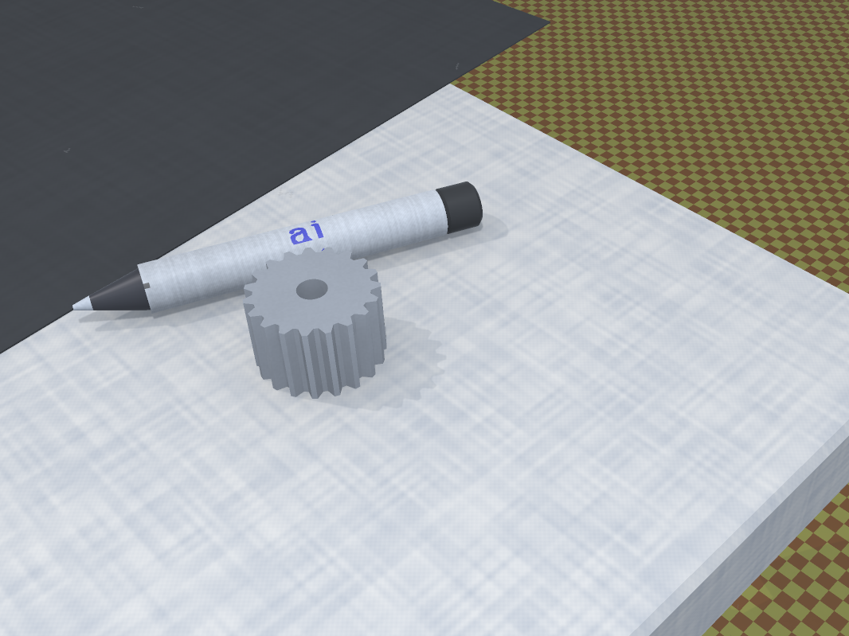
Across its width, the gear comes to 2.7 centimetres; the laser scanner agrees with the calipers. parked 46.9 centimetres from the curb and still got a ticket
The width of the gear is 2.7 centimetres.
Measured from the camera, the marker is 23.7 centimetres away.
